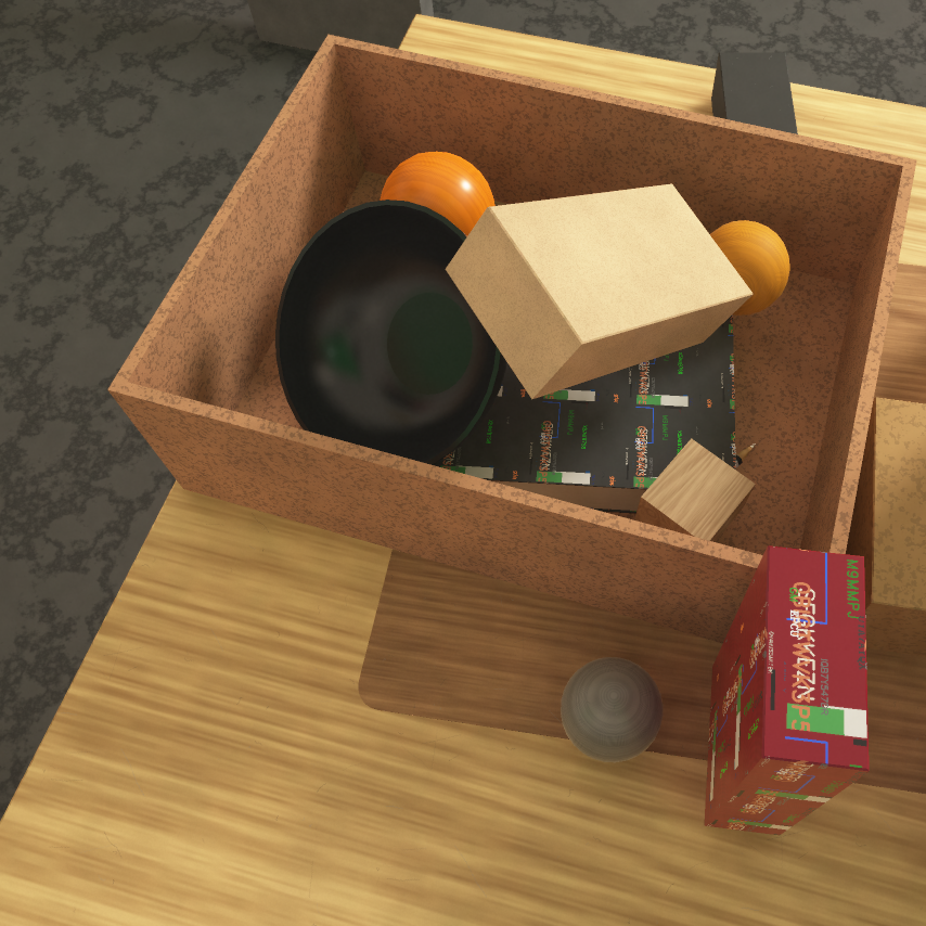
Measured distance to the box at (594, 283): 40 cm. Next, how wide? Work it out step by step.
Depth = 40.0 cm (your figure)
Edge pixels: (570, 196), (628, 367)
Span in the image = sqrt((628 - 570)**2 + (367 - 196)**2) = 181 px
Focal length ~ 980 px
Physical span = depth * span in the image / focal length = 40.0 * 181 / 980 = 7.4 cm
